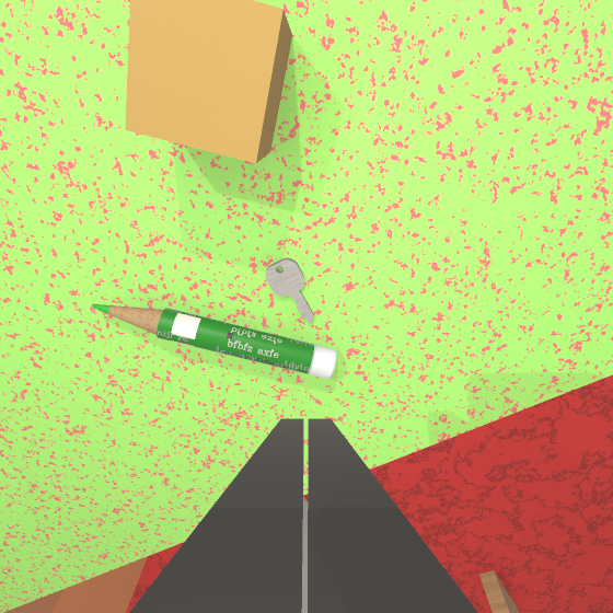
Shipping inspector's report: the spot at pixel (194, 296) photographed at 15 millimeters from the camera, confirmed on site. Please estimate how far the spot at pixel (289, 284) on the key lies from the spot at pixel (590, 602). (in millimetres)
roughly 2330 millimeters
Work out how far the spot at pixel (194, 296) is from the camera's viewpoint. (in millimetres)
It looks closer to 219 millimeters, so I'd double-check that 15 millimeters.
